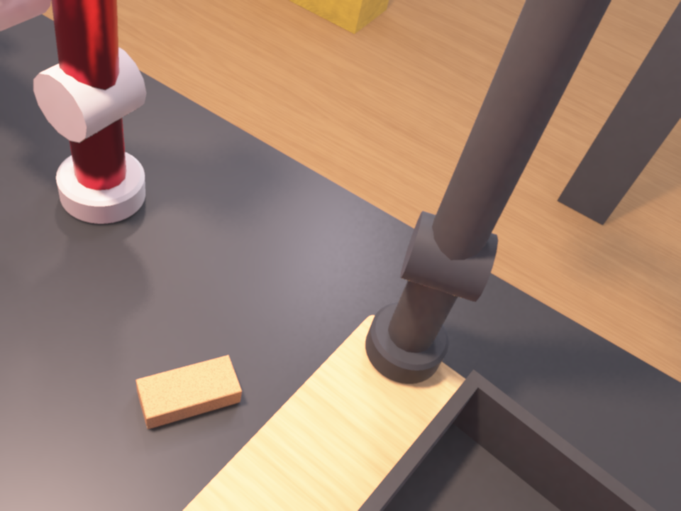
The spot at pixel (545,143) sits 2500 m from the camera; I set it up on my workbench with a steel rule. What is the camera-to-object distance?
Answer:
It looks closer to 2472 millimetres, so I'd double-check that 2500 m.
